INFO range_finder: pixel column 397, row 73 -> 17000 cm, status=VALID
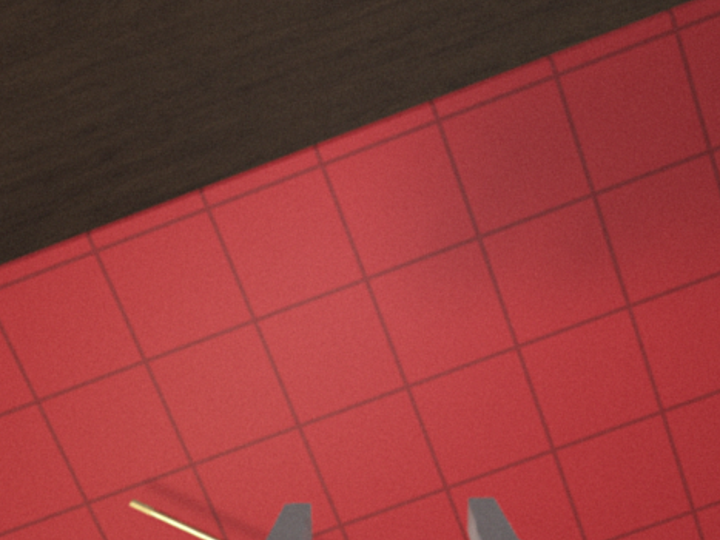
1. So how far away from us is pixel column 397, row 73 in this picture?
That 17000 cm doesn't fit this picture. I'd estimate 93.9 cm.
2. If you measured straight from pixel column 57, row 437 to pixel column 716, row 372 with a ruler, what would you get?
29.5 cm
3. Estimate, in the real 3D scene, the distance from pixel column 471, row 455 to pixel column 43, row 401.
19.2 cm
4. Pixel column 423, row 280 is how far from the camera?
22.4 cm
